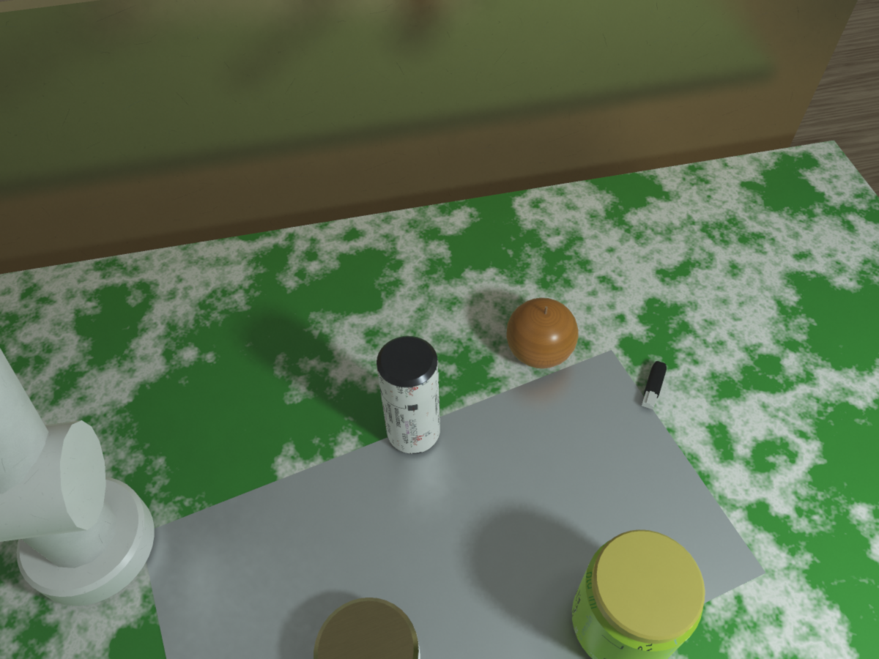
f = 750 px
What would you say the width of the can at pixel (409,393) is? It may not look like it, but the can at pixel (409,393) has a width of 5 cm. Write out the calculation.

Physical span ≈ 5.0 cm (as stated)
There's nothing to calculate: the width is 5.0 cm.
